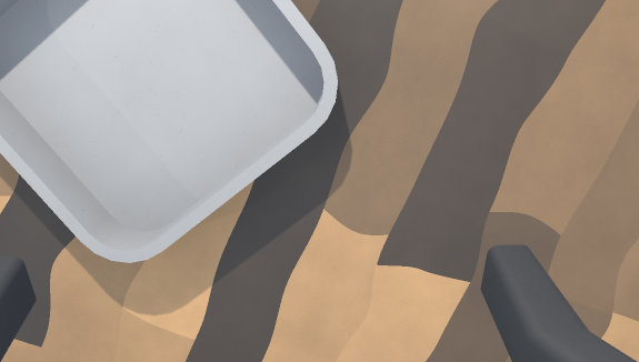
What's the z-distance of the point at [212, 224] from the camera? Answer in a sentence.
It's about 36.1 centimeters away.
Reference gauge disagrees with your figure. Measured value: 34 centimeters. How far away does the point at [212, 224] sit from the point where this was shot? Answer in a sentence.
The stated value is 34 centimeters.
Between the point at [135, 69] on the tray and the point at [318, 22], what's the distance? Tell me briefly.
Straight line: 10.7 centimeters.
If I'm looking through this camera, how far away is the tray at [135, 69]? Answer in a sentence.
It's 31.6 centimeters away.
